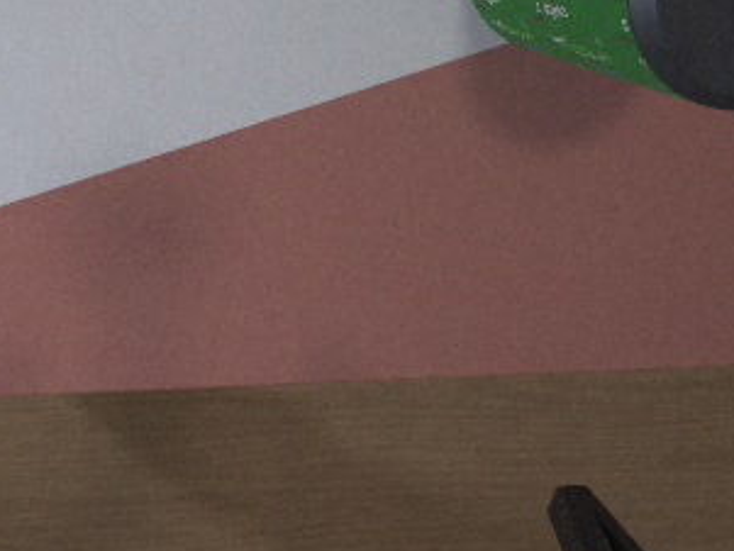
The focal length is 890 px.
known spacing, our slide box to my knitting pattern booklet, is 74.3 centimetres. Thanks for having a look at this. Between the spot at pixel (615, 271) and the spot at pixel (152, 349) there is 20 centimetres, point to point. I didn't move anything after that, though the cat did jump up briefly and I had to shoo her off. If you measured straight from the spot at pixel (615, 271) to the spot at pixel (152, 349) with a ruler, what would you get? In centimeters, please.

From what you told me, 20 centimetres.

